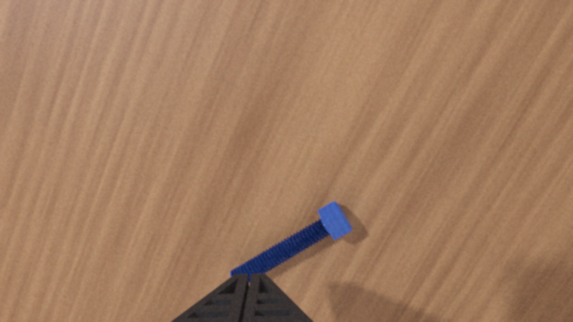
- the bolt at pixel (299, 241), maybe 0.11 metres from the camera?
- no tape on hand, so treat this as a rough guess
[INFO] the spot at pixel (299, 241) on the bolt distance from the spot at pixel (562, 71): 0.114 metres
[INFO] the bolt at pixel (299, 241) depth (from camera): 0.138 metres
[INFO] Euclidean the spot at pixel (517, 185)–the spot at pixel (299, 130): 0.088 metres
